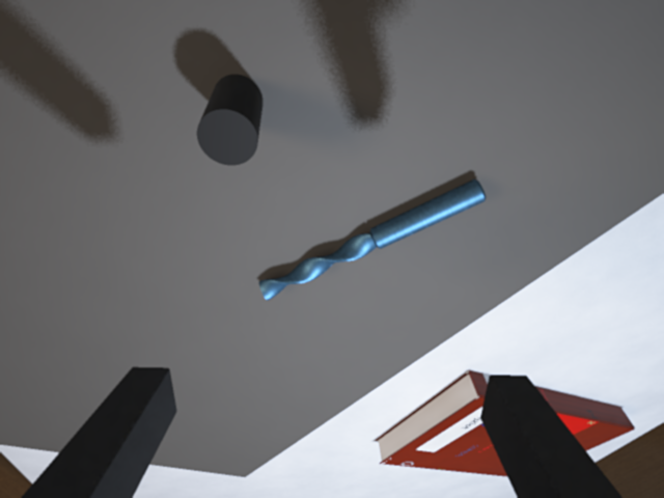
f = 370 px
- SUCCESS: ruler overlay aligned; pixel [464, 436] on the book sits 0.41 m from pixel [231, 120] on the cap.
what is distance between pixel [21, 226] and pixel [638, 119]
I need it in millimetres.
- 342 millimeters.
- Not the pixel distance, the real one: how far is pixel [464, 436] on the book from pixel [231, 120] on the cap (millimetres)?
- 410 millimeters.
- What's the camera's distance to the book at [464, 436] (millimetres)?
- 405 millimeters.
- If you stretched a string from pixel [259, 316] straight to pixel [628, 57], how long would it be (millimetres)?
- 262 millimeters.
